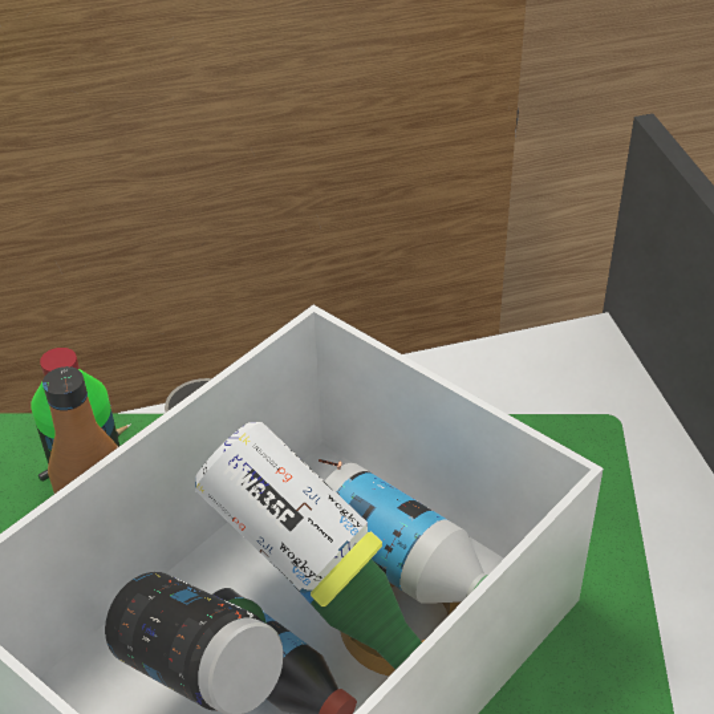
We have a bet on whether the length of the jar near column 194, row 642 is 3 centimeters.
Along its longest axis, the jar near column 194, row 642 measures 13.8 centimeters.
